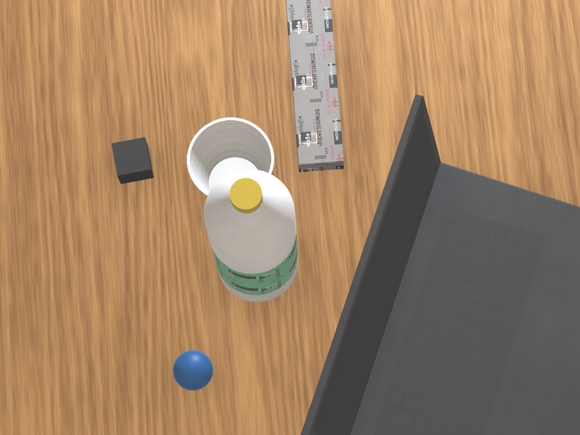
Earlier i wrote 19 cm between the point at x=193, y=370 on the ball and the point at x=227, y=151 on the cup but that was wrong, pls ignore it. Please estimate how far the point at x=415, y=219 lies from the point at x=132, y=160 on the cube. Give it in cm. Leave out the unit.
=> 31
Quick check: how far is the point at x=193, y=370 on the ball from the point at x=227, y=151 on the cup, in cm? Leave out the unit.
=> 25
